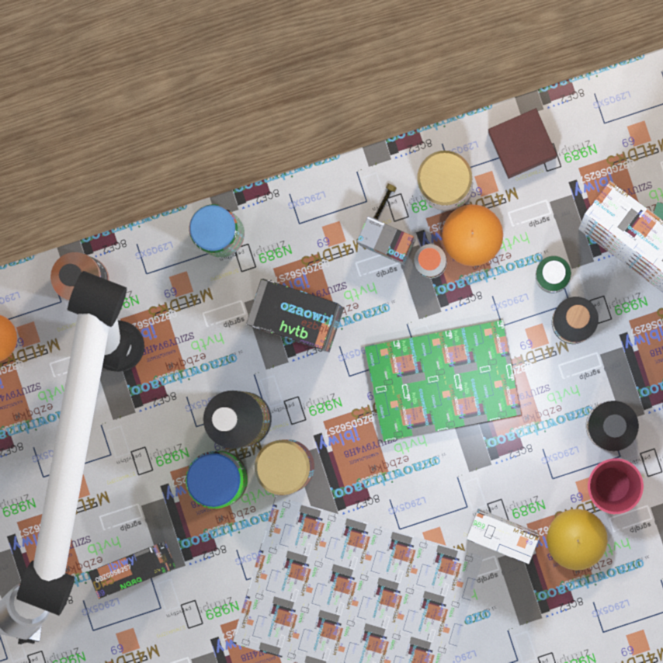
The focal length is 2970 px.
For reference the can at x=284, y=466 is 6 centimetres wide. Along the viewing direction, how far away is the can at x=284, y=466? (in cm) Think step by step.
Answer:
Real size ~ 6.0 cm (as stated)
Endpoints: (255, 467), (314, 467)
Size in pixels = 314 - 255 = 59 px
Distance = focal length * real size / size in pixels = 2970 * 6.0 / 59 = 302.0 cm
